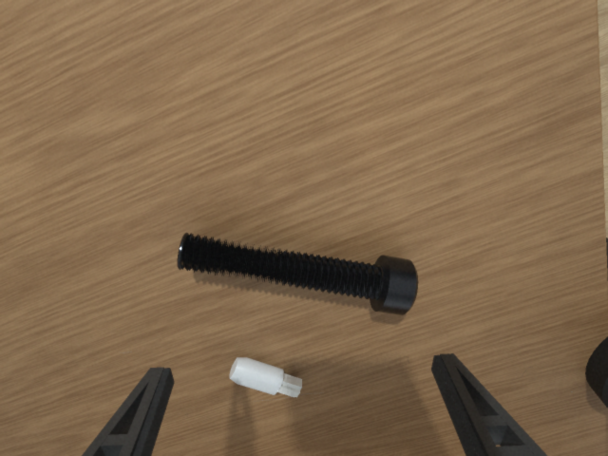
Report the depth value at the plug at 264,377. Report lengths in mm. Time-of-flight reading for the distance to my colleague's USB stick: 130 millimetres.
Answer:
The camera is 246 millimetres from the plug at 264,377.
